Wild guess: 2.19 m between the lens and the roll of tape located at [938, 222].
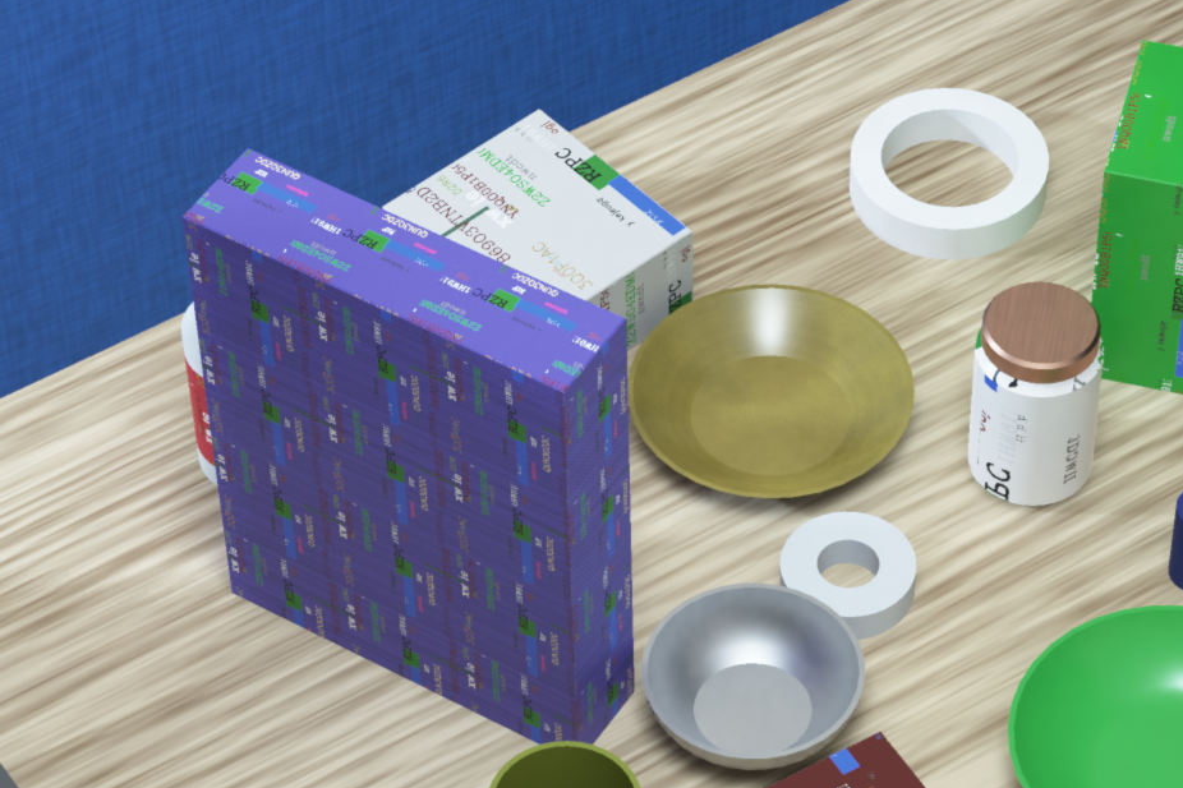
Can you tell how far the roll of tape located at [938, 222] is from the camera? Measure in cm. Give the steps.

Actual span ≈ 10.7 cm
Opposite edges: (851, 173), (1046, 173)
Span in pixels = 1046 − 851 = 195 px
Focal length ≈ 4380 px
Depth = focal length × actual span / span in pixels = 4380 × 10.7 / 195 = 240.3 cm
